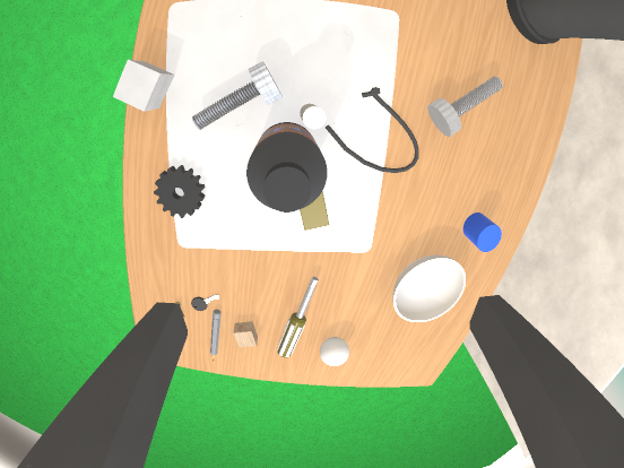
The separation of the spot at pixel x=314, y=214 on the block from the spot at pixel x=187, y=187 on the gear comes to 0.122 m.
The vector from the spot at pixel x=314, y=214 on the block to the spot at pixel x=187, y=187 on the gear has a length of 0.122 m.
